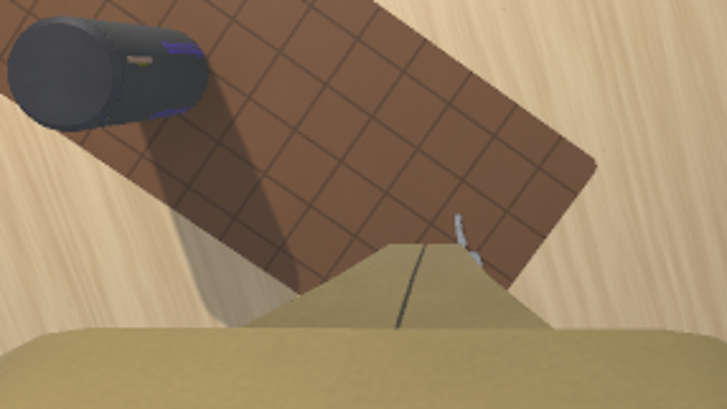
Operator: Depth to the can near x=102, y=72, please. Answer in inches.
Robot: Approximately 14.9 inches
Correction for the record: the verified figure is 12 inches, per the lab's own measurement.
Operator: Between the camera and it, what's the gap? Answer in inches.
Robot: 12 inches
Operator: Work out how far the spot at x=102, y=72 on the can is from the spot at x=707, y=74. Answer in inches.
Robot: Approximately 12.8 inches
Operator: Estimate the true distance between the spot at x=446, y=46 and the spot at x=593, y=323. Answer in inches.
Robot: Approximately 7.8 inches
